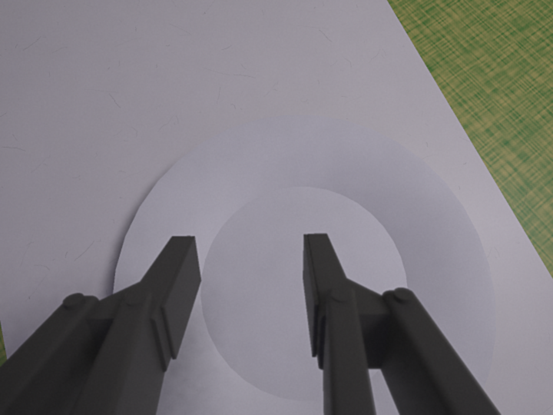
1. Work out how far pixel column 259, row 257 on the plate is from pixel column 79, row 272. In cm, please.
around 11.3 cm
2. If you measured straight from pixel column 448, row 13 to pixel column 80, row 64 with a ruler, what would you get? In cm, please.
around 29.4 cm
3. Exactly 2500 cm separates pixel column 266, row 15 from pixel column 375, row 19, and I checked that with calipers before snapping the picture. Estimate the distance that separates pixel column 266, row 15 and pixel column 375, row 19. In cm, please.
It looks closer to 8.8 cm, so I'd double-check that 2500 cm.
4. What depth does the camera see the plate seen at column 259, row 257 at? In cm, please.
around 20.8 cm
